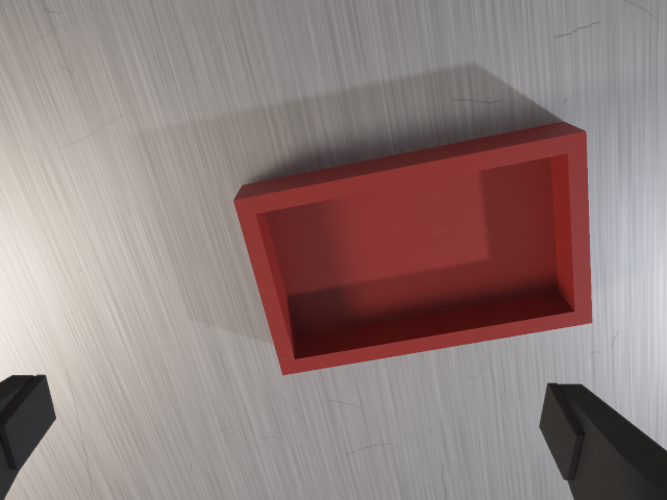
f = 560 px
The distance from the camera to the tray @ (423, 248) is 261 mm.
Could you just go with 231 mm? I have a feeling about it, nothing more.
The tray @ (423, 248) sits 261 mm from the camera.
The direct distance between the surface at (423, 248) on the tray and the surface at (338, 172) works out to 56 mm.
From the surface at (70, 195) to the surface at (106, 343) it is 78 mm.
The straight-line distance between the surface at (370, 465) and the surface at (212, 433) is 90 mm.
